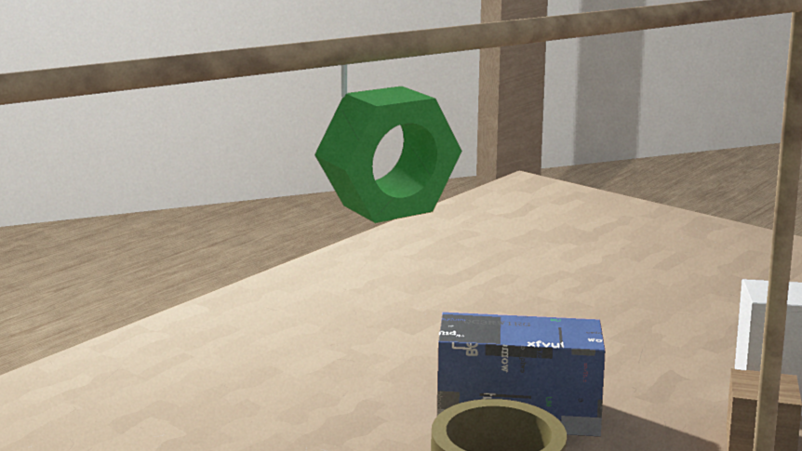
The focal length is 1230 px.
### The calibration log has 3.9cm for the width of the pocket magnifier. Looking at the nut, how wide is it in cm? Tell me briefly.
3.6cm wide.

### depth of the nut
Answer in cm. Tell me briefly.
It's about 34cm away.

